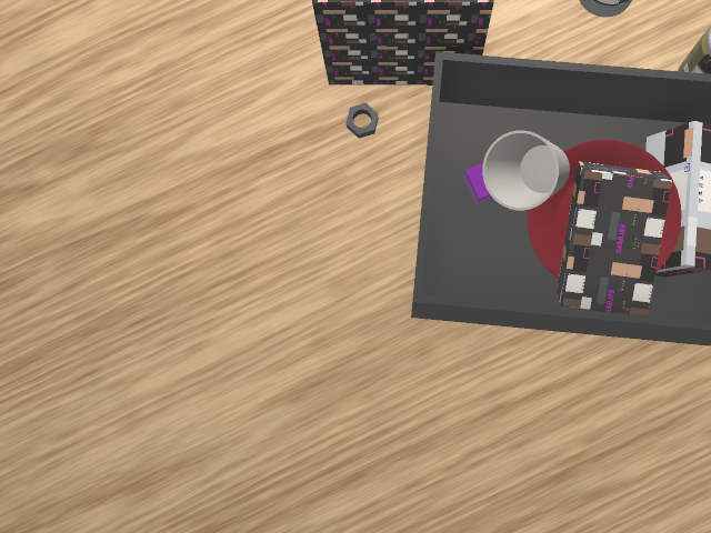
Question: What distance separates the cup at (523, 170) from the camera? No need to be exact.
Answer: 135 centimeters

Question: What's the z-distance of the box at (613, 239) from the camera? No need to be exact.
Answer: 128 centimeters

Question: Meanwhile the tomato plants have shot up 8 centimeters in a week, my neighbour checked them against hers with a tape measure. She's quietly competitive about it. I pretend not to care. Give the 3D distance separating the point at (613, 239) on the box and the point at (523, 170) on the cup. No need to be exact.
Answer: 15 centimeters

